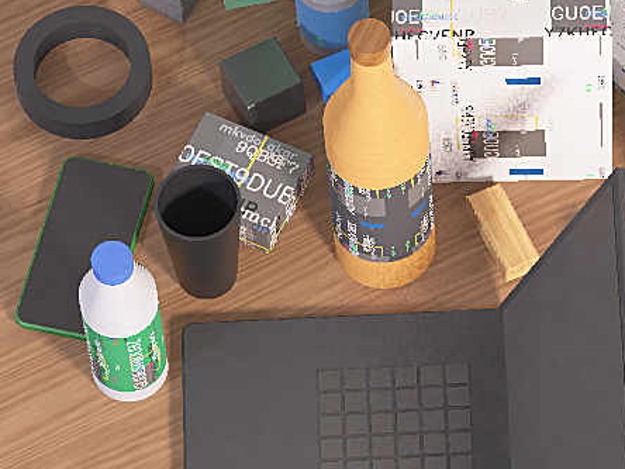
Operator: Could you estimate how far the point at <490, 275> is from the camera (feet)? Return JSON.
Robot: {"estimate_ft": 13.3}
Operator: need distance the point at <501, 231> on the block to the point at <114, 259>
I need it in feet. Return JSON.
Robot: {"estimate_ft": 1.1}
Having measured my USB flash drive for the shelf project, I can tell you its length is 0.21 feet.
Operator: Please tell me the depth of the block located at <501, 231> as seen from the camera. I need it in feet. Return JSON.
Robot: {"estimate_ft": 13.3}
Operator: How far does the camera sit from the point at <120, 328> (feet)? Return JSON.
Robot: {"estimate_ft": 12.9}
